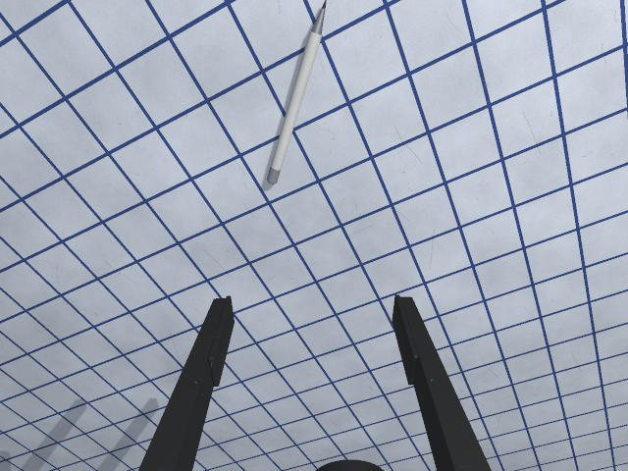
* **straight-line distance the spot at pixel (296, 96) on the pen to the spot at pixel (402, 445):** 37.7 centimeters
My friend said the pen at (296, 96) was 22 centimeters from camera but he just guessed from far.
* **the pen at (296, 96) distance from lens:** 22.8 centimeters
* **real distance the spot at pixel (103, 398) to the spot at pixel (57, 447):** 11 centimeters
